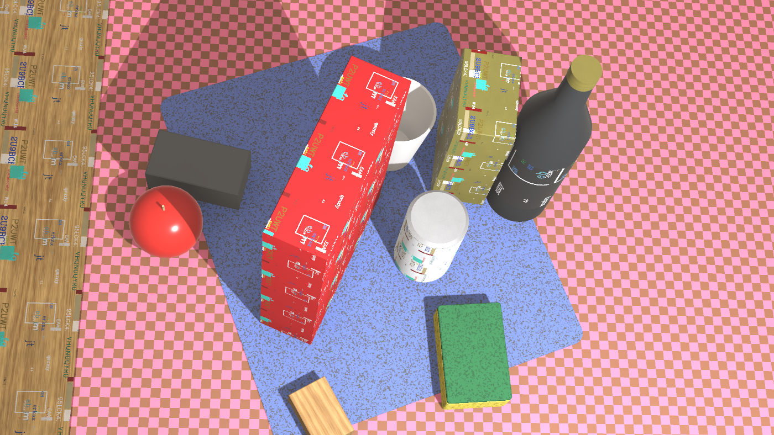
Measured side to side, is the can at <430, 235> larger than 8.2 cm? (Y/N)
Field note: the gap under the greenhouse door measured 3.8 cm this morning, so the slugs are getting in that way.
N

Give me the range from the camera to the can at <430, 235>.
roughly 117.4 cm

